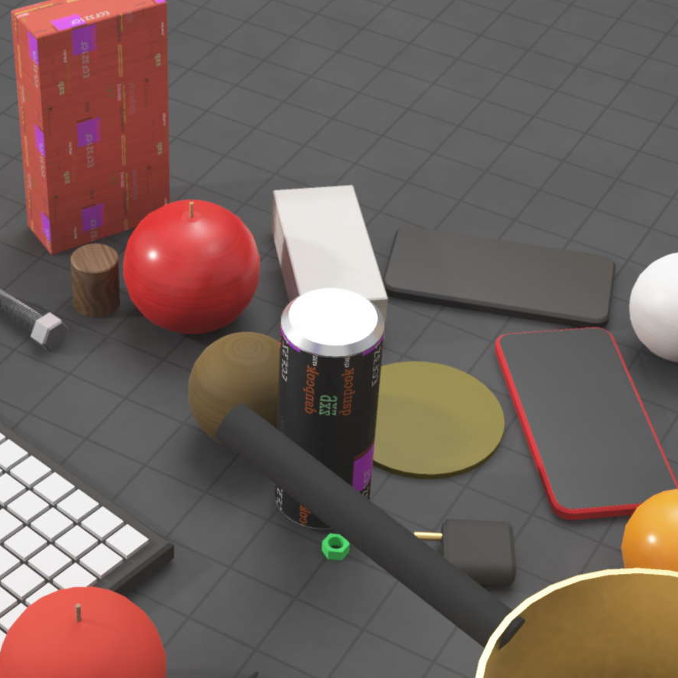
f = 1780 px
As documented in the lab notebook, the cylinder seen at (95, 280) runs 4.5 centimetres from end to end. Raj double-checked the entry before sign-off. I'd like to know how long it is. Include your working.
Real size: about 4.5 cm (from the question)
There's nothing to calculate: the length is 4.5 cm.
